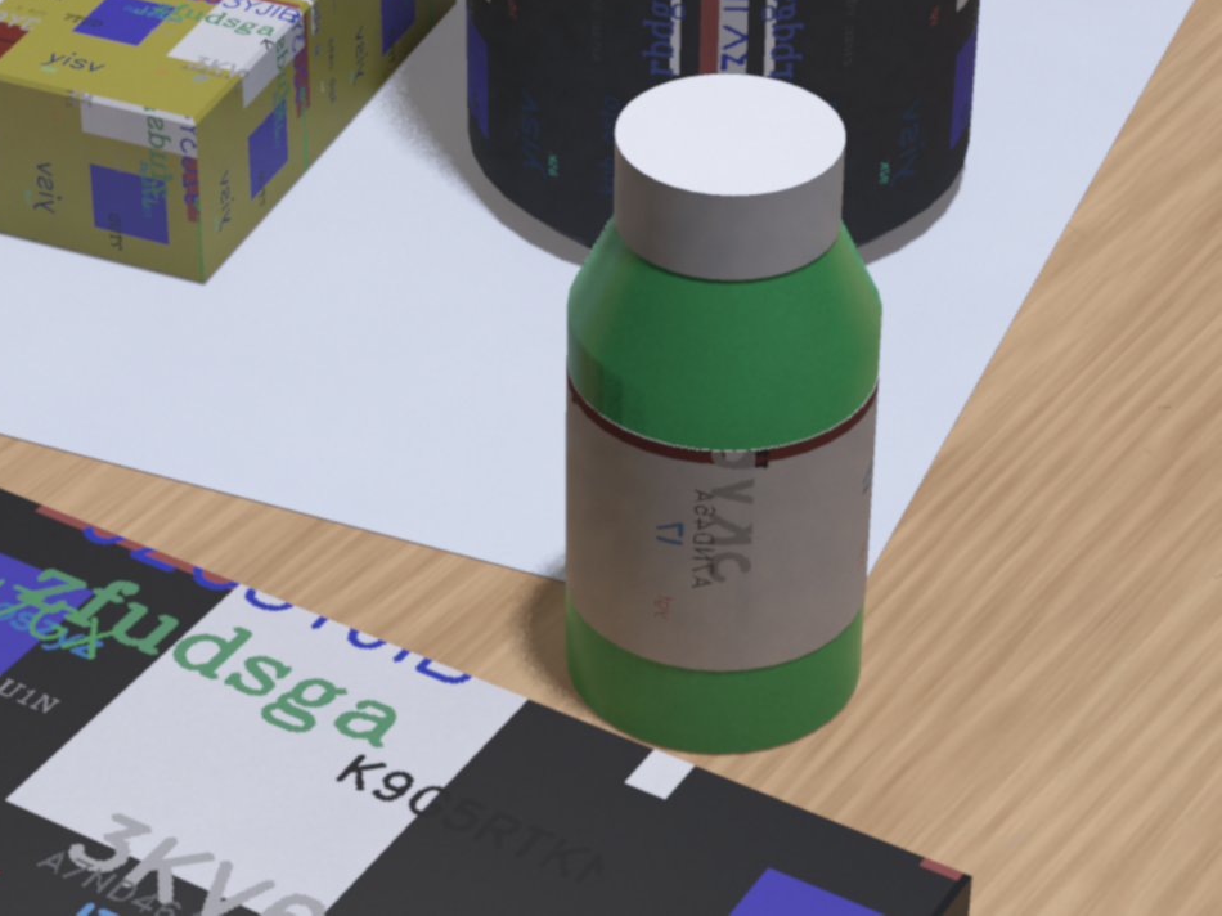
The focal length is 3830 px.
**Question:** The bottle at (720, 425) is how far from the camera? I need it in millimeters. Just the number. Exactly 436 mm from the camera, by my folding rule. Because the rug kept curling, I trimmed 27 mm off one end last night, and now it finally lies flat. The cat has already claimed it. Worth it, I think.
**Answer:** 436

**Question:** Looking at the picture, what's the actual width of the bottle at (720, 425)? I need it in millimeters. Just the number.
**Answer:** 36

